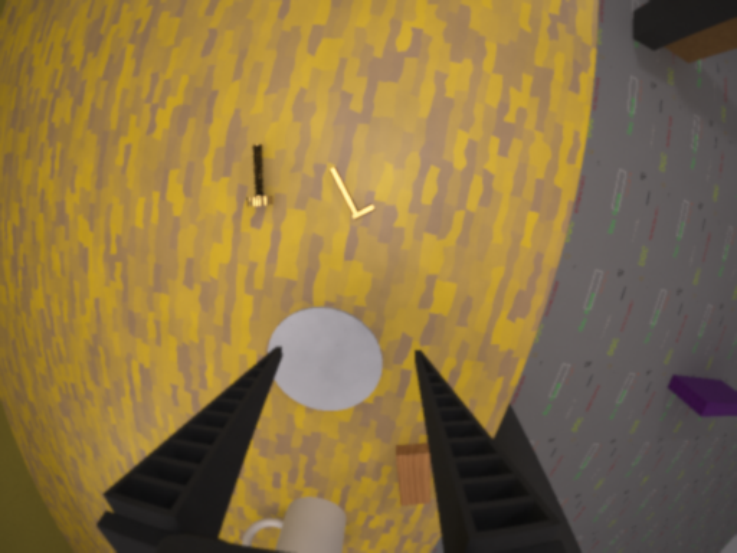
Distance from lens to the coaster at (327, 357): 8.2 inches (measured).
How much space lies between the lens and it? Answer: 8.2 inches.
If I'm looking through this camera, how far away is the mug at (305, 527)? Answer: It's 8.4 inches away.
